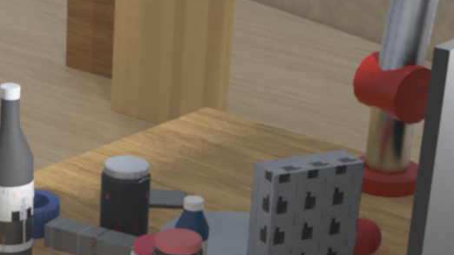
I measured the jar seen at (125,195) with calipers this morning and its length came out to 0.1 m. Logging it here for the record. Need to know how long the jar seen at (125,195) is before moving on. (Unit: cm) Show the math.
Real size = 10.0 cm (as stated)
No estimate is needed, so the answer is 10.0 cm.
